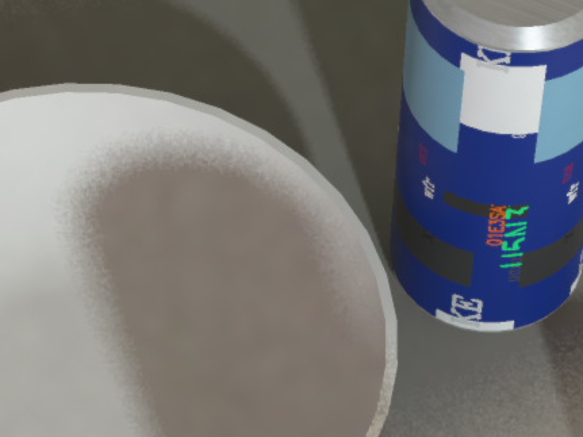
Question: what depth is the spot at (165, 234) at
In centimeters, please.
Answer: Approximately 109.7 cm

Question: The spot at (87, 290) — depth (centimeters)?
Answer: Approximately 109.3 cm

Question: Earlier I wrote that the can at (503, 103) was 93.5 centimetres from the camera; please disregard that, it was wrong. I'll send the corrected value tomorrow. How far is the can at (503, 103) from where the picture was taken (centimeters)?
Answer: Approximately 100.3 cm

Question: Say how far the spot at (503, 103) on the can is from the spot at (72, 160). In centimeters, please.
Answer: Approximately 14.8 cm

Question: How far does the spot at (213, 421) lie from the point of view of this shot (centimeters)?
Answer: Approximately 107 cm

